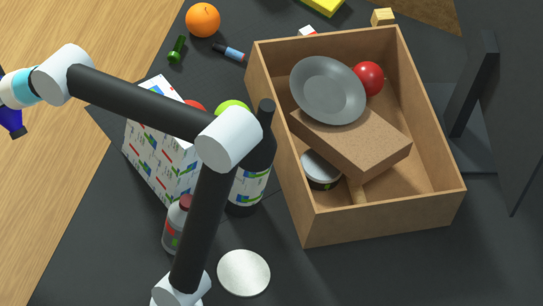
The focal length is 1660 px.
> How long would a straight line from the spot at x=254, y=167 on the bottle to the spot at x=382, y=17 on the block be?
approx. 0.59 m
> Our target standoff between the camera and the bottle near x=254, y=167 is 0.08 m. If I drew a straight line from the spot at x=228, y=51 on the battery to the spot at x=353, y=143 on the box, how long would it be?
approx. 0.35 m
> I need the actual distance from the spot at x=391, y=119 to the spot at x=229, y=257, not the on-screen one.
approx. 0.48 m
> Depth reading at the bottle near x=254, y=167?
approx. 2.96 m
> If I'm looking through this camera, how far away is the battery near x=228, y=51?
approx. 3.29 m
